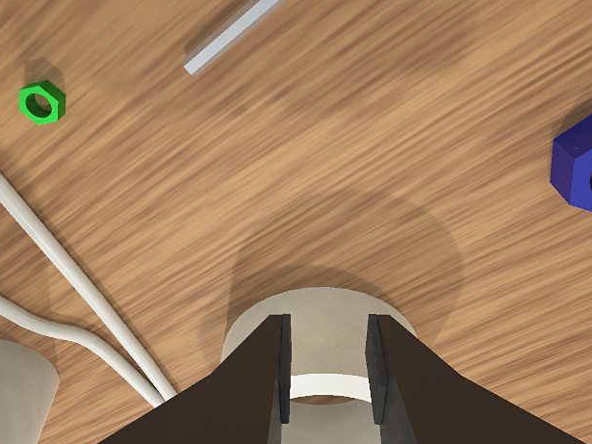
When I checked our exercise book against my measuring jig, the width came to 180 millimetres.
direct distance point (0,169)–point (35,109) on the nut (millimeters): 35
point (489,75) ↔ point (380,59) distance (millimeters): 38
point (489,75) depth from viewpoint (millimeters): 161
